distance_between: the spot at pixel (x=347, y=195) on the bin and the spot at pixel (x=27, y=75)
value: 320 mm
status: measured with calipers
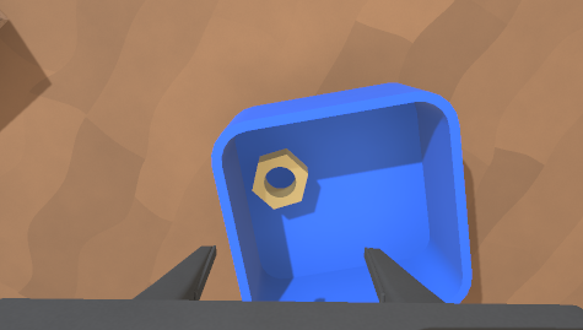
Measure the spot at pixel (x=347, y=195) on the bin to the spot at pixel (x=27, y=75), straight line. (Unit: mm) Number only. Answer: 320
